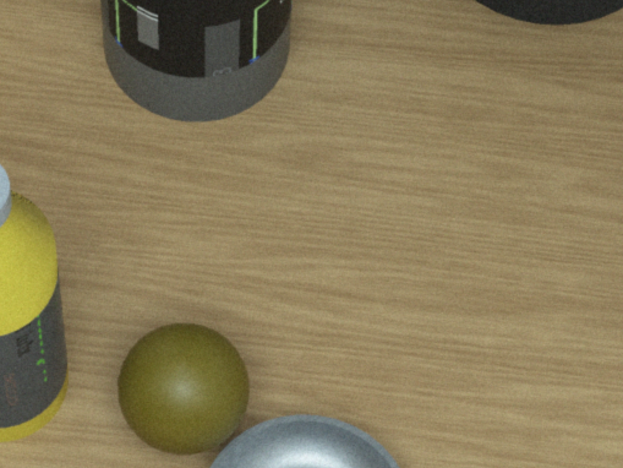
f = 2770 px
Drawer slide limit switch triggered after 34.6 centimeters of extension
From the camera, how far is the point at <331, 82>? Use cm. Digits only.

129.7

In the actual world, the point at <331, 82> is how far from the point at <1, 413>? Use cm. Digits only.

23.5

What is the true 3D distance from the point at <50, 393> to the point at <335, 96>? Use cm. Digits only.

20.9

